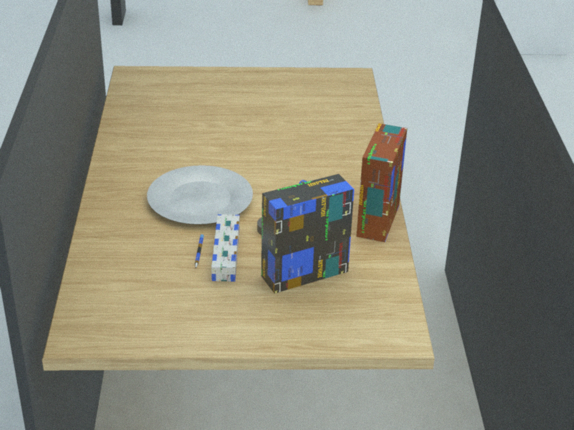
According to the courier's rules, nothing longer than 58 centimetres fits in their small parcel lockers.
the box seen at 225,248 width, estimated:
5 centimetres
